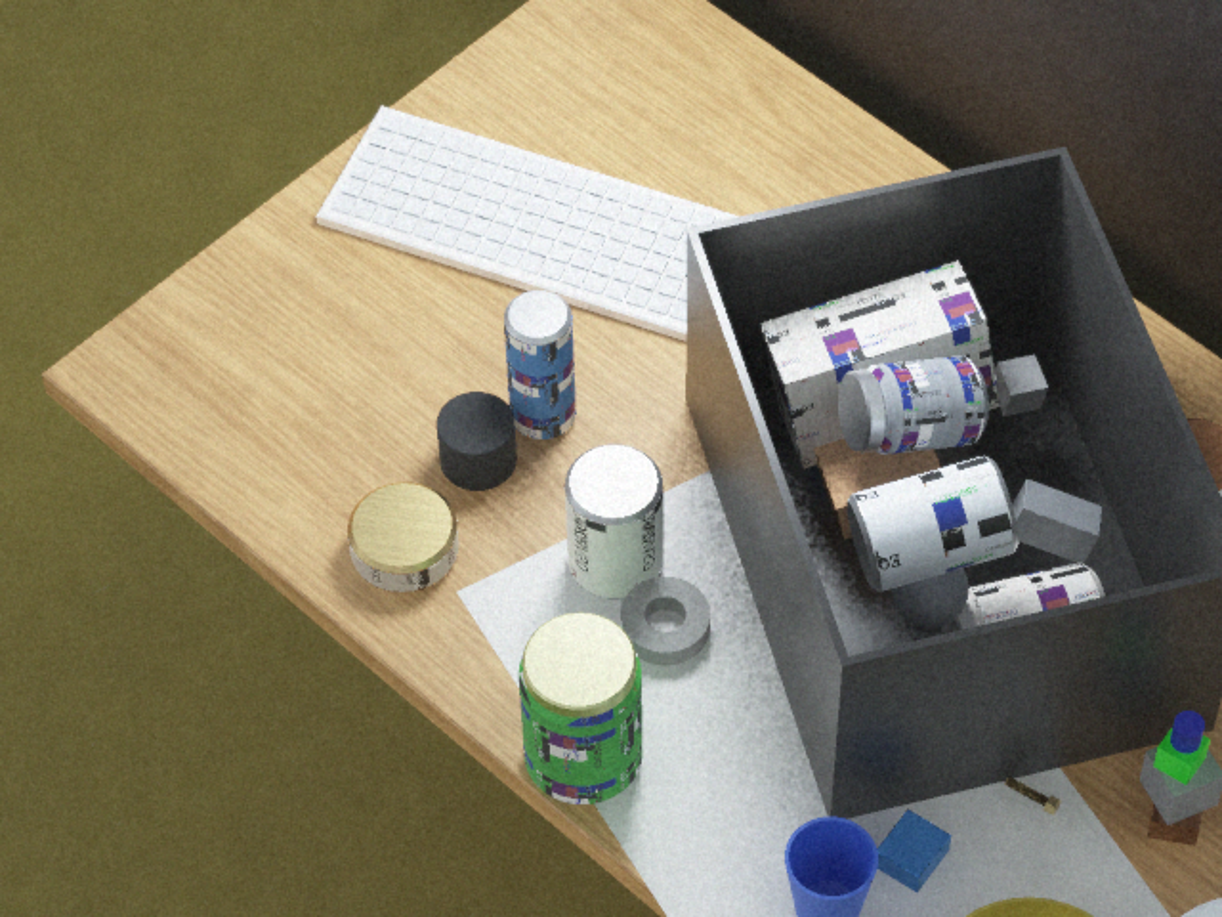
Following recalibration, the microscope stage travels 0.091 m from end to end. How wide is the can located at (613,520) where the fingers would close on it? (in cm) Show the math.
Distance ≈ 257.4 cm
Edge pixels: (568, 520), (661, 520)
Apparent span = 661 - 568 = 93 px
Focal length ≈ 3420 px
Actual span = distance × apparent span / focal length = 257.4 × 93 / 3420 = 7.0 cm
